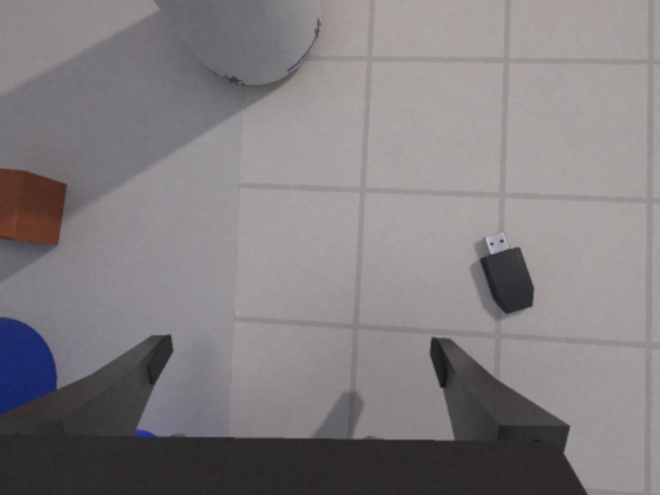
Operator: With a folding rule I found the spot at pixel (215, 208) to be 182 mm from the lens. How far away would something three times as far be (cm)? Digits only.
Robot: 54.6
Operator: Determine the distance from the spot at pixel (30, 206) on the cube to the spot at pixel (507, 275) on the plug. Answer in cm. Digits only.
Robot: 17.2
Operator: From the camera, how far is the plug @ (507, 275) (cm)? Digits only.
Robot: 16.6
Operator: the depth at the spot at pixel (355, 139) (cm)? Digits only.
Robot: 18
